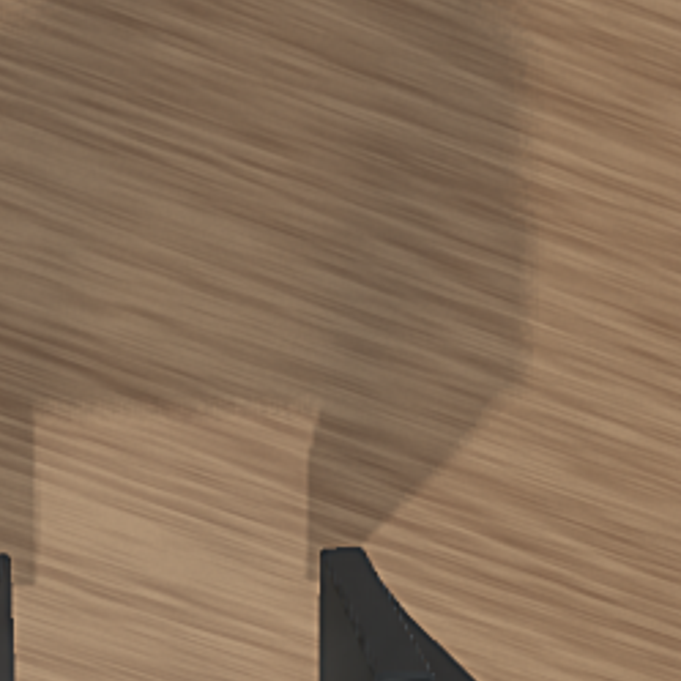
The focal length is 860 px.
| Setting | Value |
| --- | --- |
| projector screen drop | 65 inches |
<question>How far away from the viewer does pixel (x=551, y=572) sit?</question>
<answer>The camera is 6.2 inches from pixel (x=551, y=572).</answer>
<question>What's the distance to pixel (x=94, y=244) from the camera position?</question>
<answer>About 5.2 inches.</answer>
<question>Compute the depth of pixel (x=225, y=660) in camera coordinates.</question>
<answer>Close to 5.8 inches.</answer>
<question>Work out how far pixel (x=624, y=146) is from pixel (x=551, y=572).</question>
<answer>It's about 2.8 inches.</answer>
